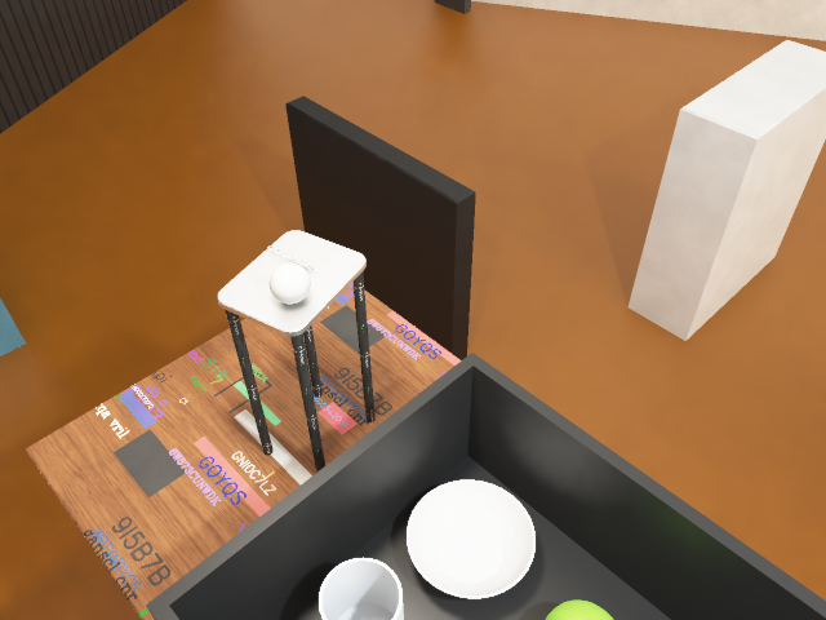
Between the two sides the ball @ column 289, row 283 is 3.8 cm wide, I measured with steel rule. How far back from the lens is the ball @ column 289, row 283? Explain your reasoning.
Real size ≈ 3.8 cm (as stated)
Edges: (270, 282), (310, 282)
Apparent size = 310 - 270 = 40 px
Focal length ≈ 730 px
Depth = focal length * real size / apparent size = 730 * 3.8 / 40 = 69.3 cm
